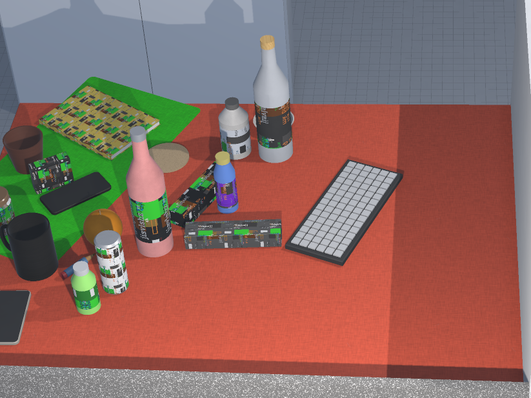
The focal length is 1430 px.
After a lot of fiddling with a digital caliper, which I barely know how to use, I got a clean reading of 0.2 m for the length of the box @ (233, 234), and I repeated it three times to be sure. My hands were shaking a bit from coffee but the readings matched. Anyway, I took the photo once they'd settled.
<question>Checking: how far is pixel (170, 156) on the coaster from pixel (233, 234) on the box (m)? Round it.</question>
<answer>0.3 m</answer>
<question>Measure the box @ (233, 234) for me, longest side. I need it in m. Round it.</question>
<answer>0.2 m</answer>
